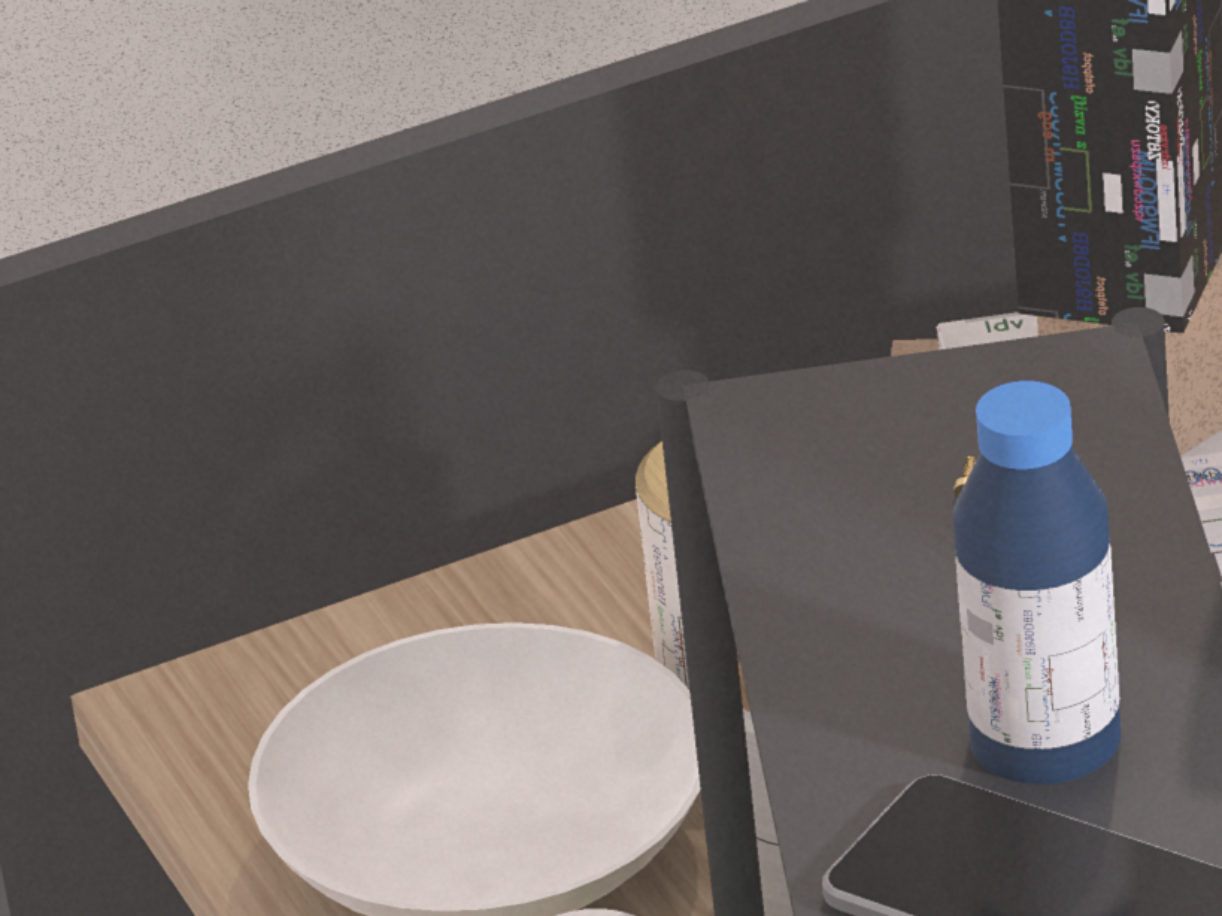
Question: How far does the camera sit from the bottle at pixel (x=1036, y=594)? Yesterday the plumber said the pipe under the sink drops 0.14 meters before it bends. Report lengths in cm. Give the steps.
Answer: Physical span ≈ 4.9 cm
Endpoints: (959, 587), (1111, 577)
Span in the image = √((1111 − 959)² + (587 − 577)²) = 152 px
Focal length ≈ 6400 px
Depth = focal length × physical span / span in the image = 6400 × 4.9 / 152 = 206.3 cm
